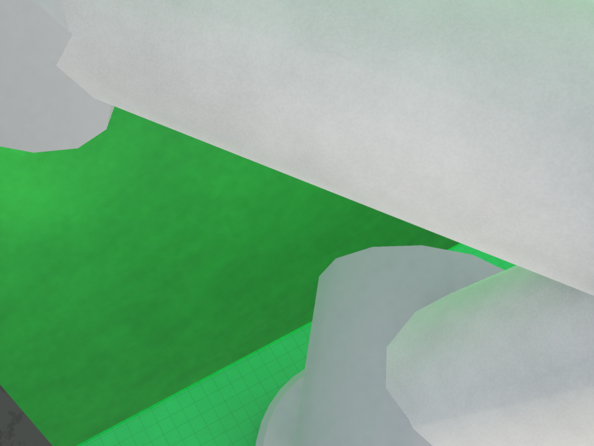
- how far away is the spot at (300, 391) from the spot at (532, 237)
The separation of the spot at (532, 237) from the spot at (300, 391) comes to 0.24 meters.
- Straight line: 0.24 meters.
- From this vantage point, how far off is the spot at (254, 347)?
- The camera is 1.049 meters from the spot at (254, 347).
